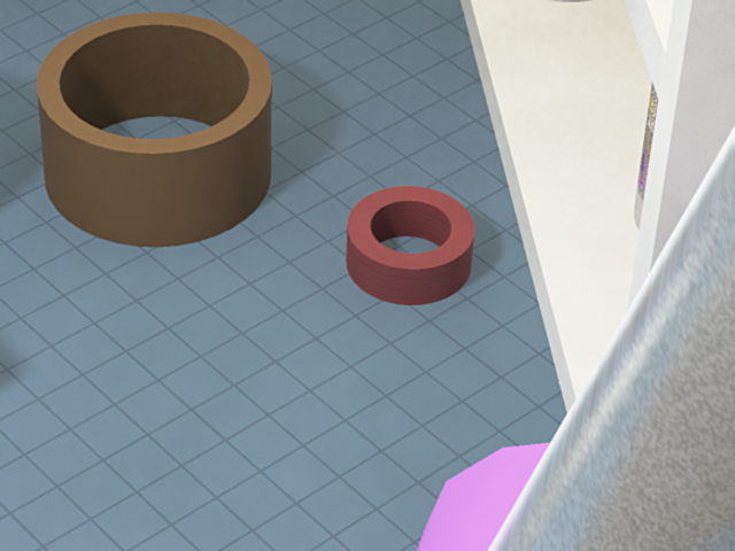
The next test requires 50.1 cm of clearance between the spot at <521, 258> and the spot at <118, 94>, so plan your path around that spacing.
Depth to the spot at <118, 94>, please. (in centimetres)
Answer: around 95.2cm
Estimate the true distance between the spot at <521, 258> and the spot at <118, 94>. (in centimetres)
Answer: around 18.6cm
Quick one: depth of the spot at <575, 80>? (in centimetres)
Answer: around 96.6cm
